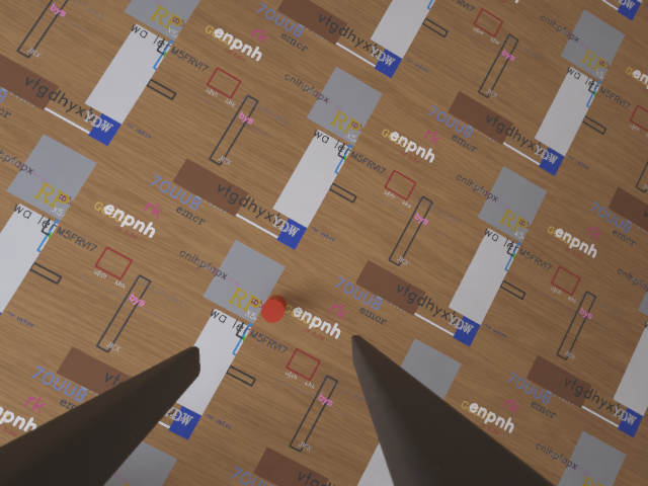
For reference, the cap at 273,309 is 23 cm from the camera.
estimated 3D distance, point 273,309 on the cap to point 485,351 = 21.1 cm.
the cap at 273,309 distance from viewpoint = 23 cm.
